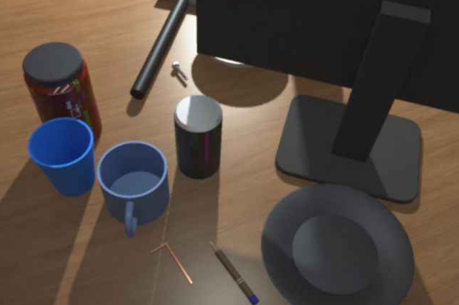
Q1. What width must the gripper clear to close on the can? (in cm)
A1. 6.3

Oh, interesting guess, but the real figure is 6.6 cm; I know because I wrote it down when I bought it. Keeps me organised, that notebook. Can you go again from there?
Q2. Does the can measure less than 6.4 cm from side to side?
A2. No.

